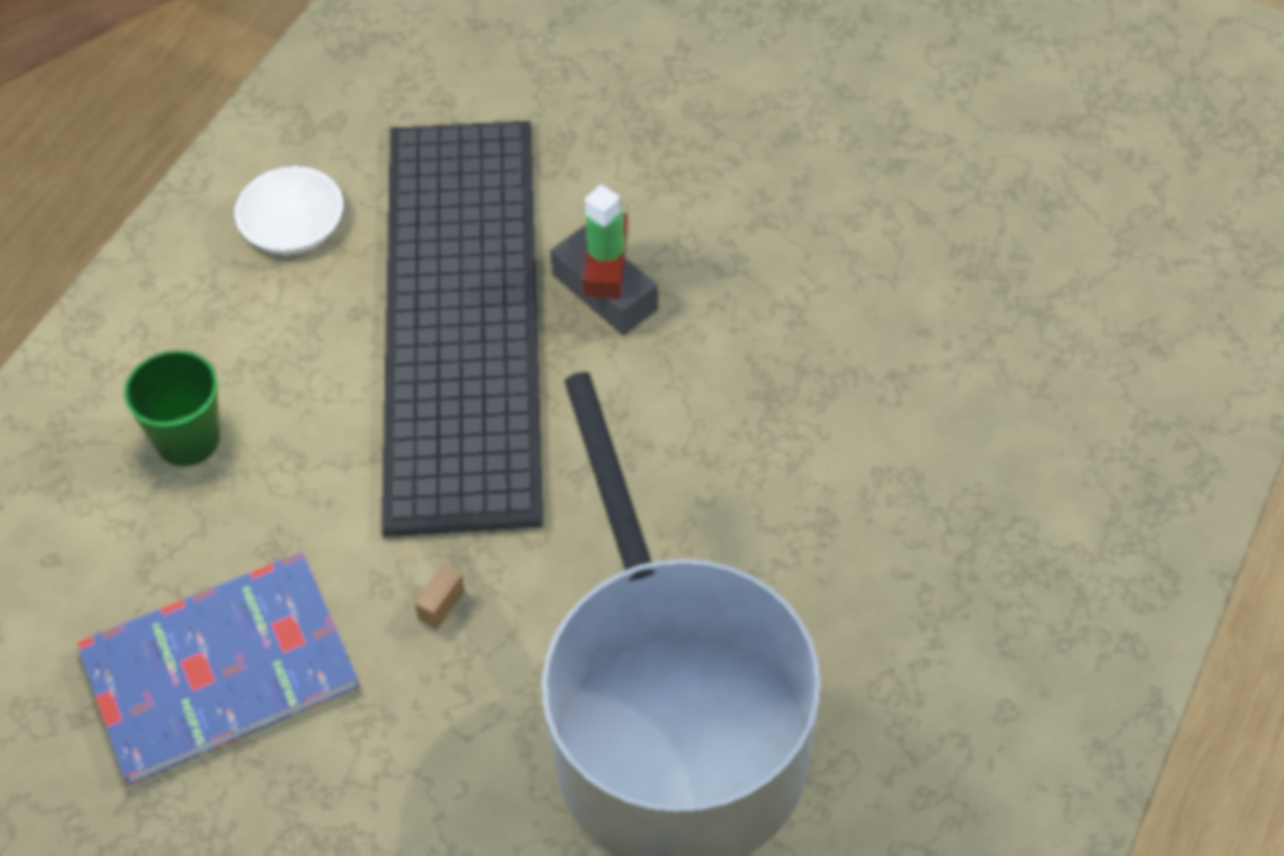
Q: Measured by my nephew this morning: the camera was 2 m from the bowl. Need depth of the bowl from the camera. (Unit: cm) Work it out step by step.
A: Distance from the camera = 200.0 cm, as given
Answer: 200.0 cm
